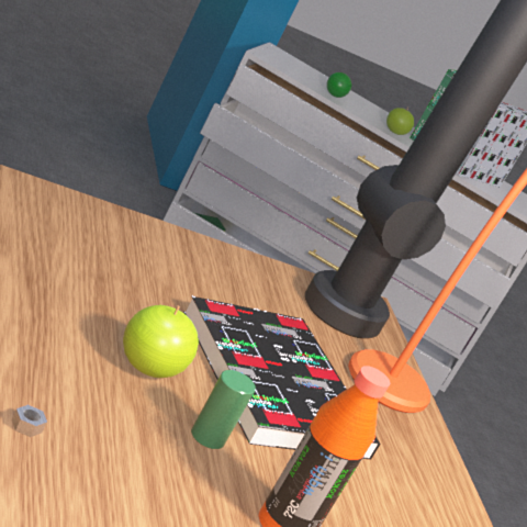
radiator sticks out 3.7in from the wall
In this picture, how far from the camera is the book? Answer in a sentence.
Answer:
It's 53.4in away.
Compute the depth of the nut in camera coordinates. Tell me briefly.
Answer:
Close to 42.5in.
